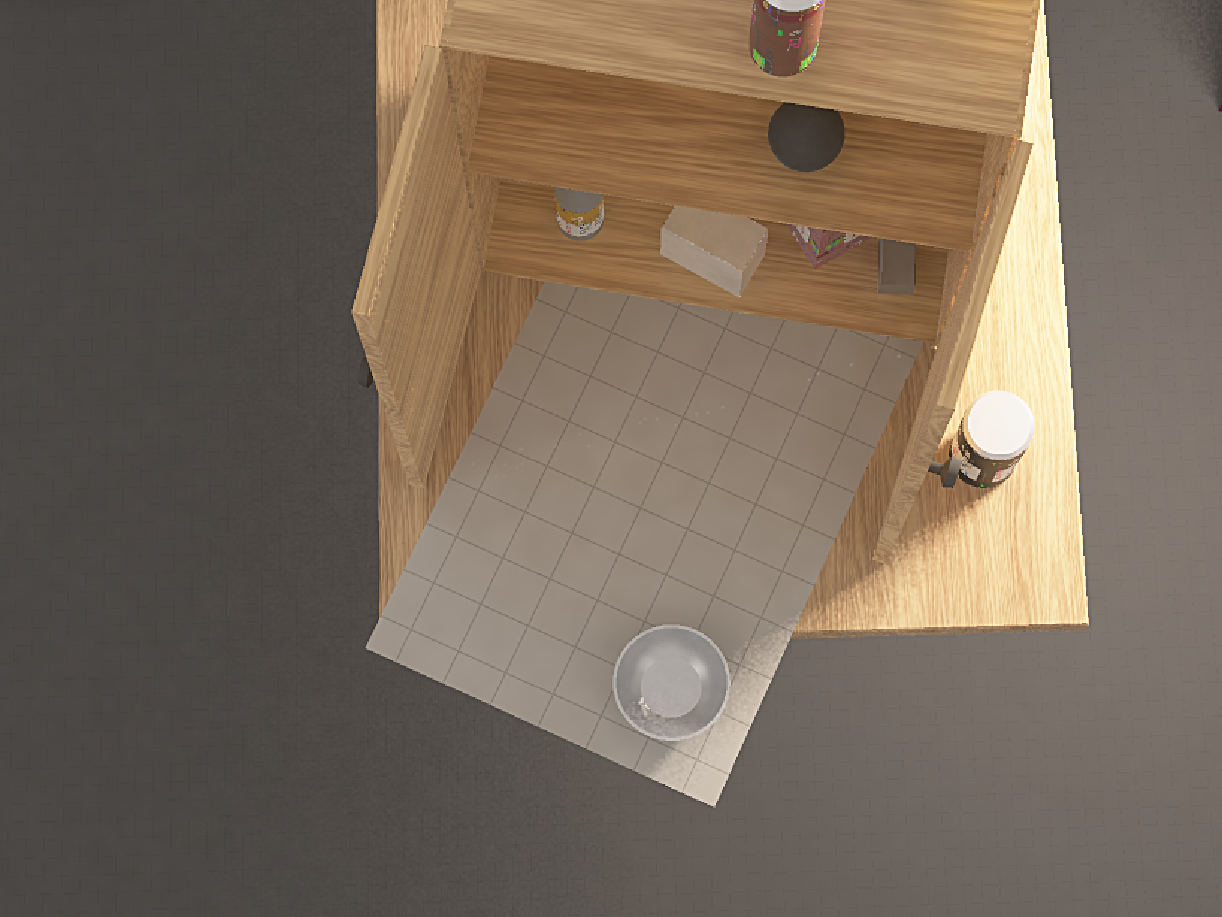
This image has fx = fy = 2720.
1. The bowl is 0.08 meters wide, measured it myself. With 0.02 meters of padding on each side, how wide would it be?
0.12 meters
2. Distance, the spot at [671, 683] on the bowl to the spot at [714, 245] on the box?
0.31 meters
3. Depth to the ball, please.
1.73 meters
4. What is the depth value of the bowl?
1.9 meters
